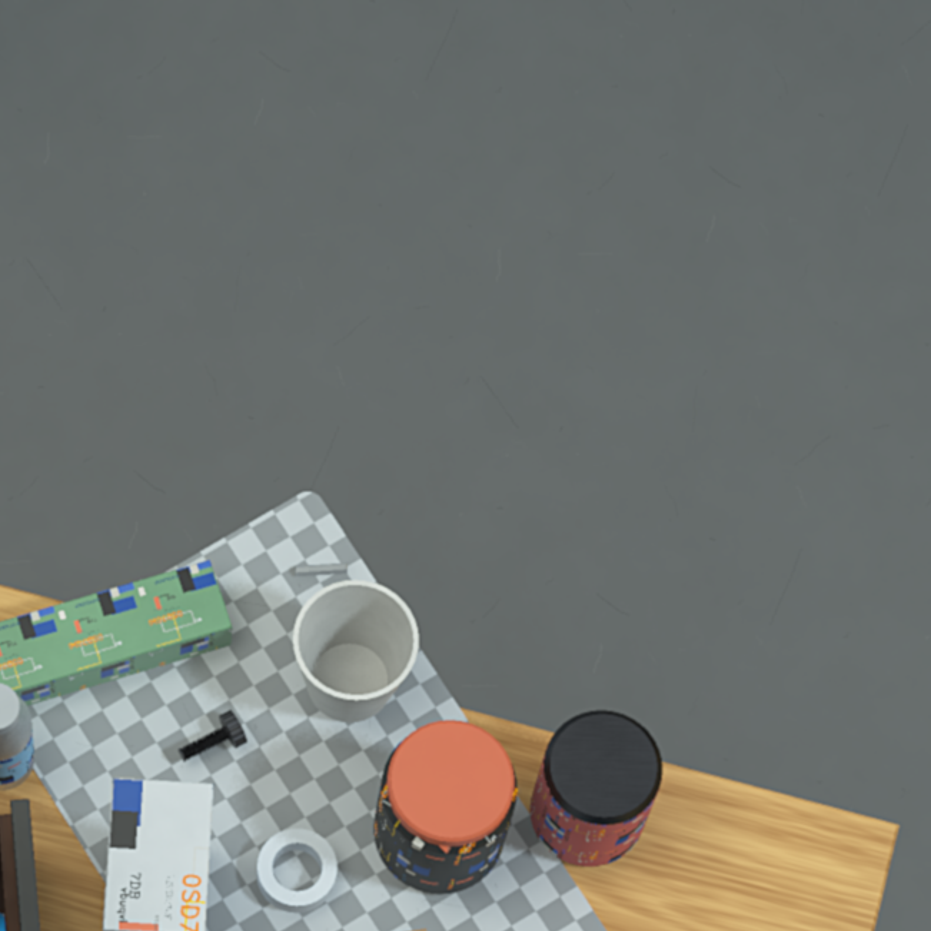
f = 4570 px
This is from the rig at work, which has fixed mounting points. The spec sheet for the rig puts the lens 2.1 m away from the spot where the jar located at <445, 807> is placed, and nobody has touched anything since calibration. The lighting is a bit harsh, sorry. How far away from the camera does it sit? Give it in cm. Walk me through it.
Depth ~ 210.0 cm (from the question)
There's nothing to calculate: the depth is 210.0 cm.
